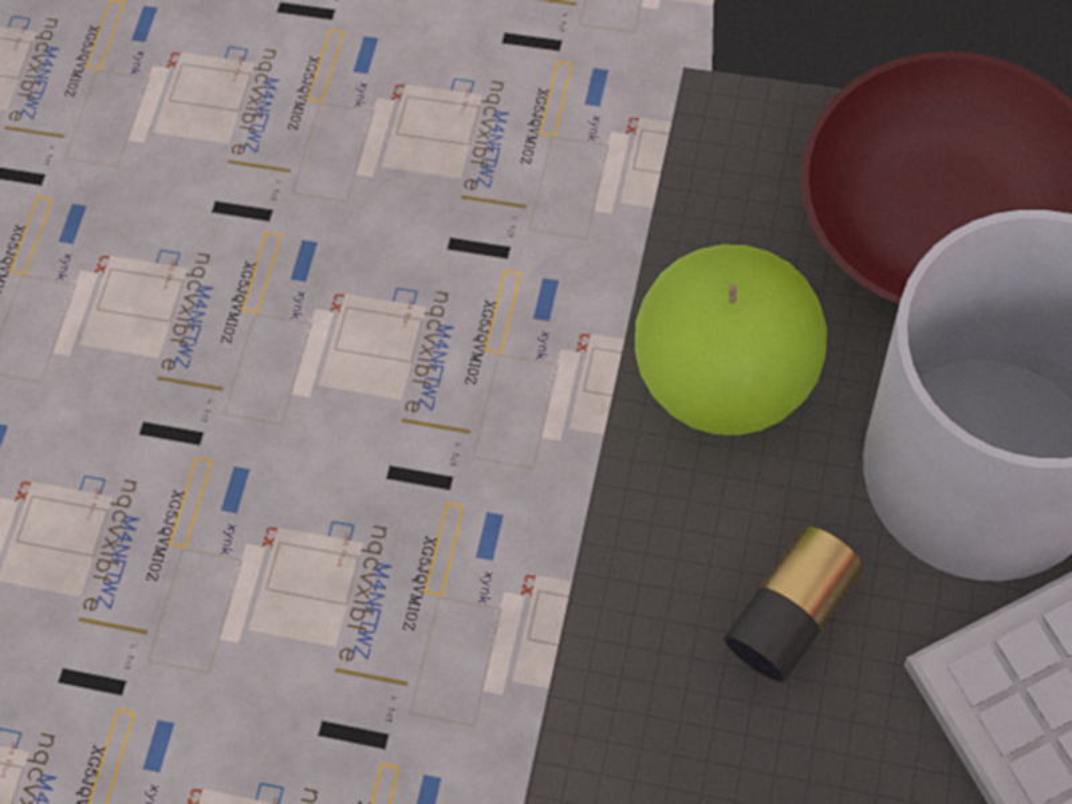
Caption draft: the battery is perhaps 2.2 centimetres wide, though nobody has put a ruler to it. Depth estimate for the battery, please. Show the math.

Actual span: about 2.5 cm
Opposite edges: (764, 582), (824, 625)
Span in the image = sqrt((824 - 764)^2 + (625 - 582)^2) = 74 px
Focal length: about 1730 px
Distance = focal length * actual span / span in the image = 1730 * 2.5 / 74 = 58.4 cm
